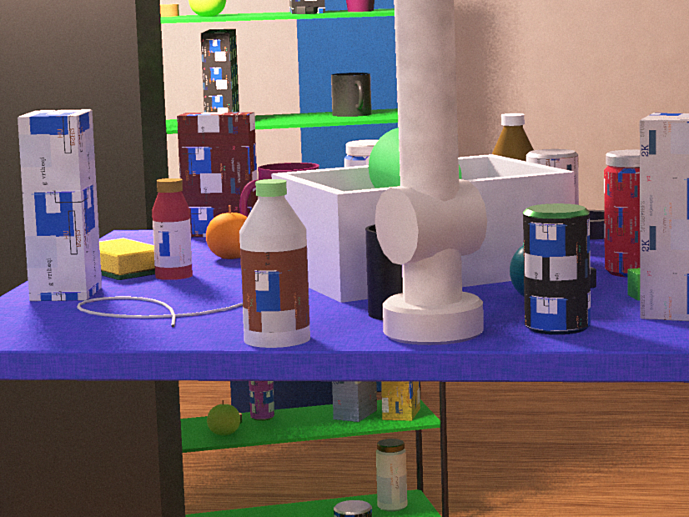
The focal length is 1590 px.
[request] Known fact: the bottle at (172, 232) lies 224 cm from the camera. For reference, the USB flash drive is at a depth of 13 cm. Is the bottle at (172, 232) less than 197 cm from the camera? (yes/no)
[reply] No.
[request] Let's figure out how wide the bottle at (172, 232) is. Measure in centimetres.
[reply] Approximately 5 cm.
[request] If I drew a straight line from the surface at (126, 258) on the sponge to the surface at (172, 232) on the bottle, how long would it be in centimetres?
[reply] Approximately 8 cm.
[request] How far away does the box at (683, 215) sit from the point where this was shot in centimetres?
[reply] Approximately 190 cm.
